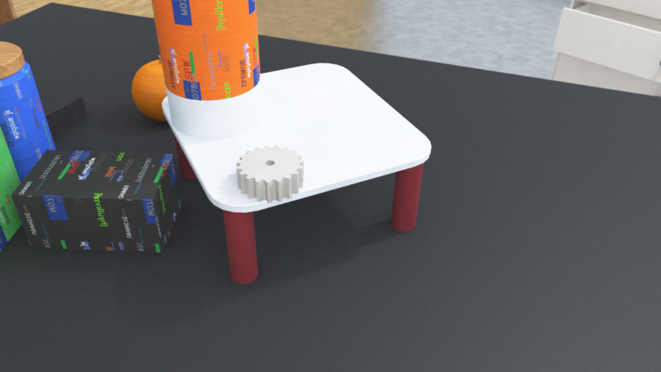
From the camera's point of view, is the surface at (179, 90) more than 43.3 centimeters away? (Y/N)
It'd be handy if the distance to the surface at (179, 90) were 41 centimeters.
Y
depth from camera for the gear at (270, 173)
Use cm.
46.5
